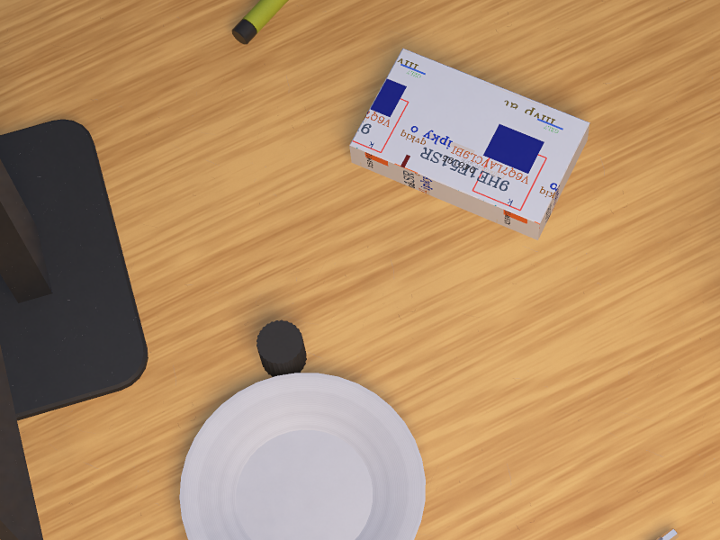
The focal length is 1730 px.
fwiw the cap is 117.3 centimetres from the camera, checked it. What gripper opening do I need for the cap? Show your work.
Distance from the camera = 117.3 cm (your figure)
Endpoints: (259, 353), (304, 342)
Span in the image = √((304 - 259)² + (353 - 342)²) = 46 px
Physical span = distance from the camera × span in the image / focal length = 117.3 × 46 / 1730 = 3.1 cm
